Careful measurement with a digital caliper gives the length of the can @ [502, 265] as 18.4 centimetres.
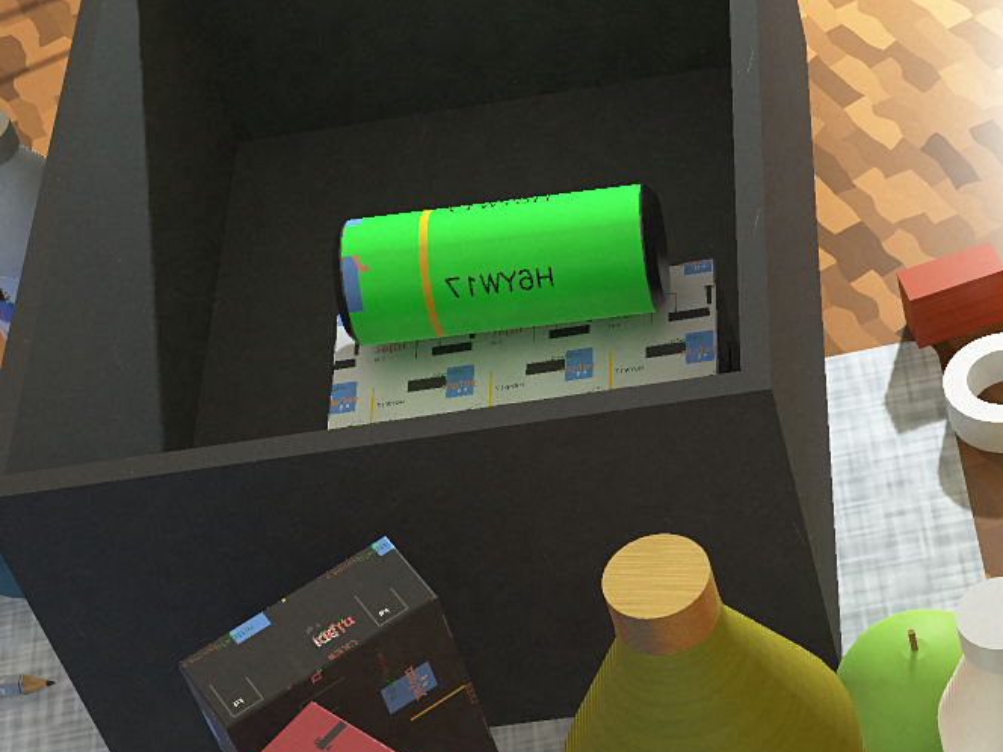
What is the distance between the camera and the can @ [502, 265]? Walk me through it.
Actual size = 18.4 cm (given)
Edges: (334, 285), (667, 246)
Apparent size = sqrt((667 - 334)**2 + (285 - 246)**2) = 335 px
Focal length ~ 2890 px
Depth = focal length * actual size / apparent size = 2890 * 18.4 / 335 = 158.7 cm
